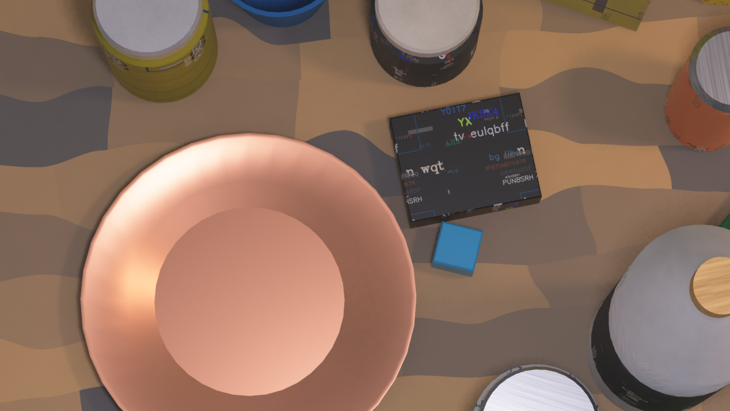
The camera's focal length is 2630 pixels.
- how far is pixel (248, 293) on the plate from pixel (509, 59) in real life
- 0.23m.
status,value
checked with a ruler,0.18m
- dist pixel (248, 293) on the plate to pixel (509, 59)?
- 0.18m.
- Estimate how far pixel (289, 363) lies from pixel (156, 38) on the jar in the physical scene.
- 0.19m.
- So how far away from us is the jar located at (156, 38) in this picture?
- 1.24m.
